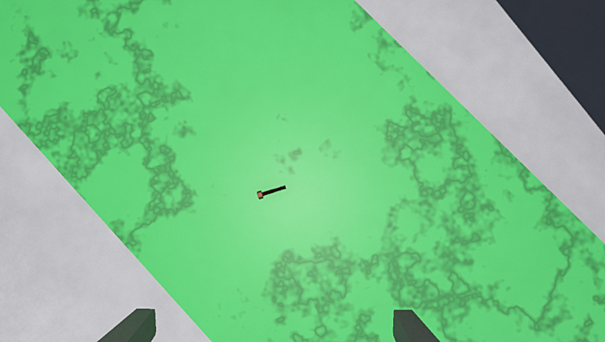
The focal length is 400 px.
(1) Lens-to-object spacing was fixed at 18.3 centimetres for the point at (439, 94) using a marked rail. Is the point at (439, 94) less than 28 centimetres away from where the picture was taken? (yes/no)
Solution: Yes
